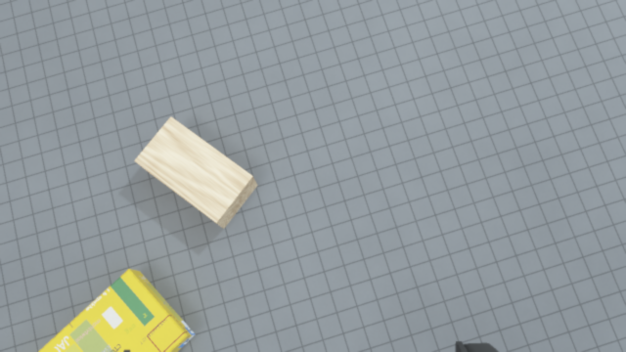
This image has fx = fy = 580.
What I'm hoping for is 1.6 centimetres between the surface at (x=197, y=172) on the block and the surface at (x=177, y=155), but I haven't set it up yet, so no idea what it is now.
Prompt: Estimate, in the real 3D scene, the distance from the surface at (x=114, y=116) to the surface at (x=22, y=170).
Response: Around 6.4 centimetres.

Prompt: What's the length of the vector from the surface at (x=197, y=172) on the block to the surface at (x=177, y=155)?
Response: The distance is about 1.5 centimetres.

